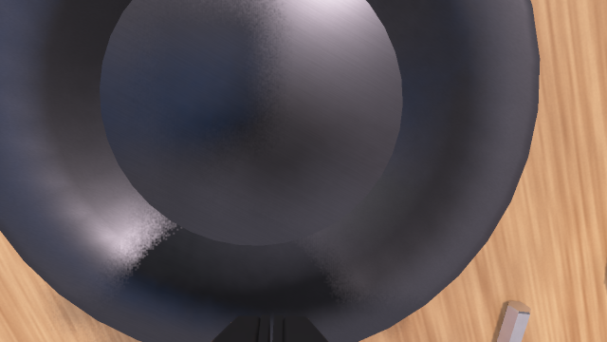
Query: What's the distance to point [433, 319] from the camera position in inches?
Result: 8 in
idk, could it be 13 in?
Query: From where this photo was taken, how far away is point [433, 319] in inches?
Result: 8 in
